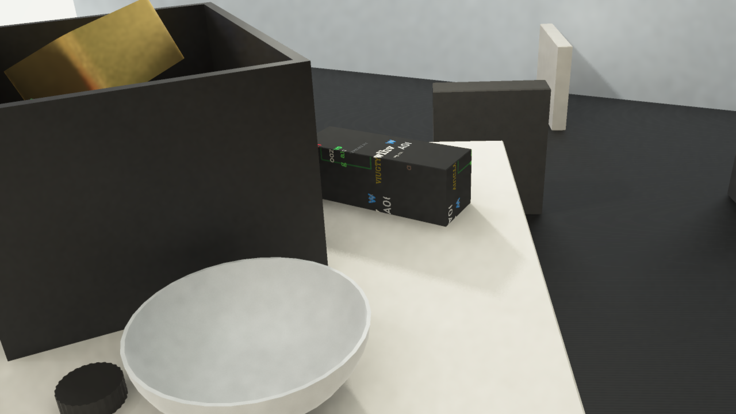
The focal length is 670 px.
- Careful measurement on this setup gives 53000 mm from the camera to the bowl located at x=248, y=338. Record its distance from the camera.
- I think there's been a mix-up: it looks like 586 mm, not 53000 mm.
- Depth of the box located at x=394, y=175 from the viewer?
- Approximately 776 mm.
